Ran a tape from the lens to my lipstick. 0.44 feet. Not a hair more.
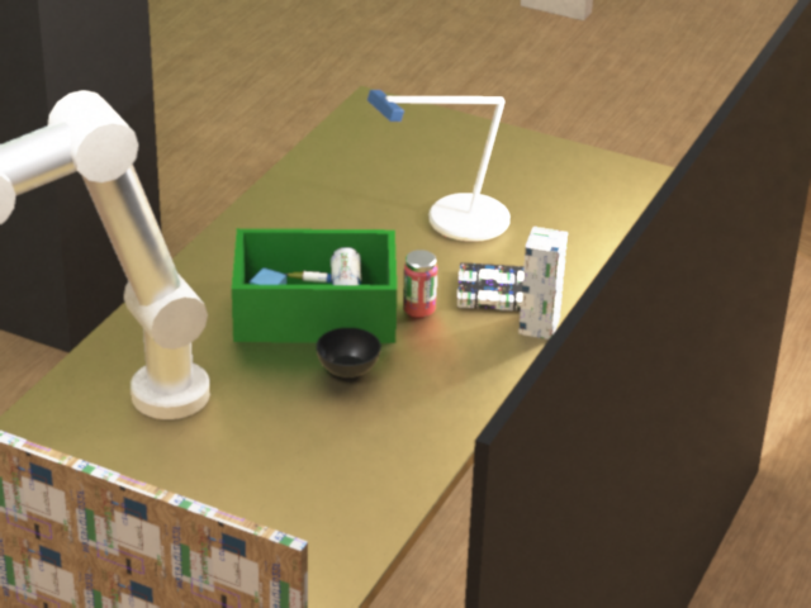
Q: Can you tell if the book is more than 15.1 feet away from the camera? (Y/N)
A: N
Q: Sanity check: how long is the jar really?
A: 0.4 feet
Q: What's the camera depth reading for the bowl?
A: 11.1 feet
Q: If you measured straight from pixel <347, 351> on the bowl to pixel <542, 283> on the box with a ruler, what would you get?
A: 1.2 feet
